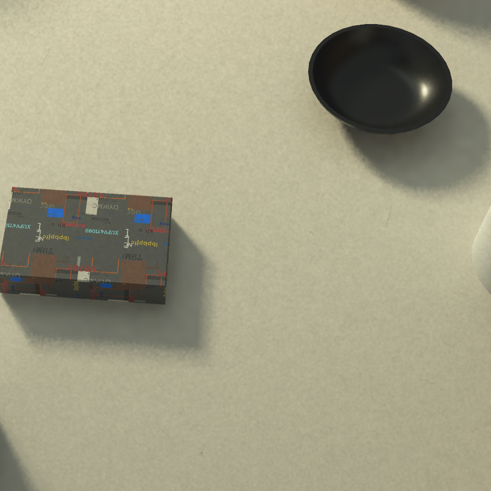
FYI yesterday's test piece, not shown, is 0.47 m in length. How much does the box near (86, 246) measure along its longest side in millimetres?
99 millimeters
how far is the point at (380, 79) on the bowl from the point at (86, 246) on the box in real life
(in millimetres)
247 millimeters
